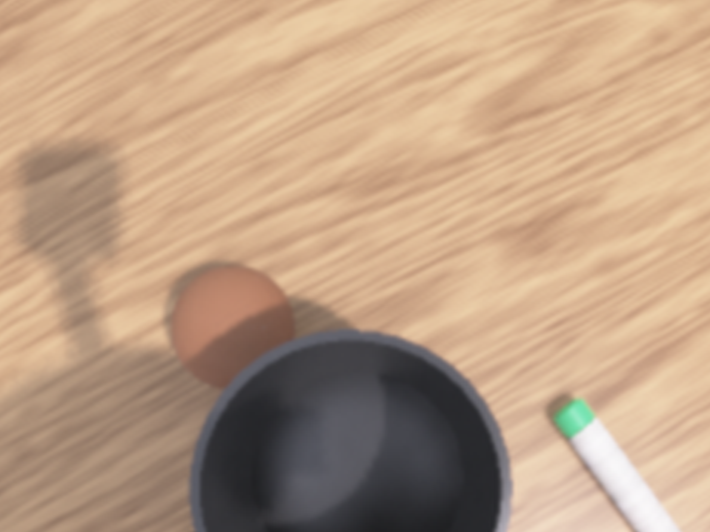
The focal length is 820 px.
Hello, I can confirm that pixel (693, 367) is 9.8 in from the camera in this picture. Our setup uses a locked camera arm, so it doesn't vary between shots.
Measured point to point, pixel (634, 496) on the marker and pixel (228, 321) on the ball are 5.1 in apart.
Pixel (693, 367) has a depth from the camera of 9.8 in.
